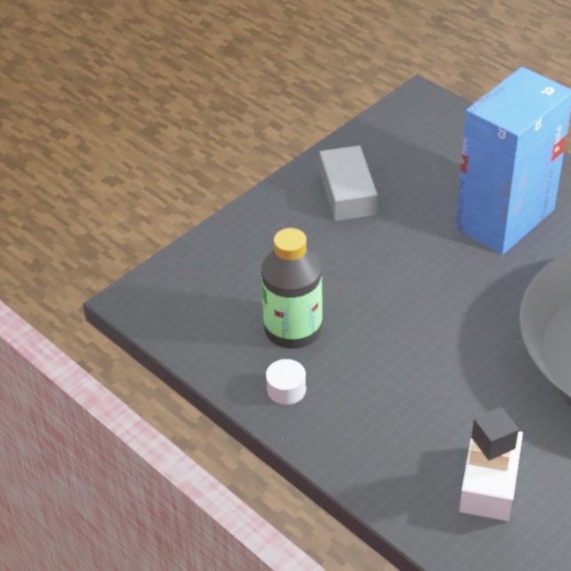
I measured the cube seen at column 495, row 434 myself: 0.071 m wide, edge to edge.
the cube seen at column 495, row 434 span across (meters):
0.071
